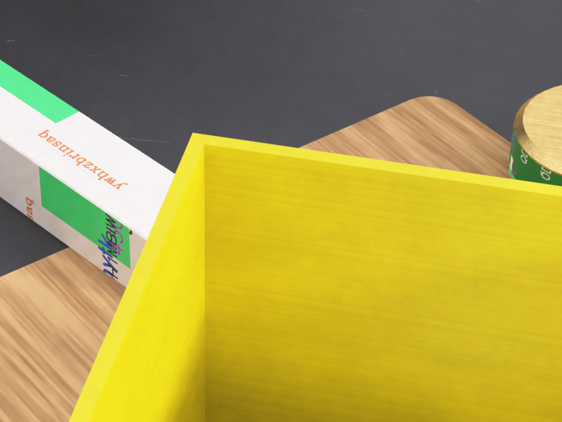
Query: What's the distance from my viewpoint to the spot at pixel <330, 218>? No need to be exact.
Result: It's 0.65 m away.
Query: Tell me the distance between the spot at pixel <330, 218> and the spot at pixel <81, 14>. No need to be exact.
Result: Approximately 0.41 m.
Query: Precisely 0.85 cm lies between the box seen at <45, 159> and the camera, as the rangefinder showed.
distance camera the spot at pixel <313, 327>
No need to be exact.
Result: About 0.69 m from the camera.
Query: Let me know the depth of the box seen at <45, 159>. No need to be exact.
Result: It looks closer to 0.85 m, so I'd double-check that 0.85 cm.
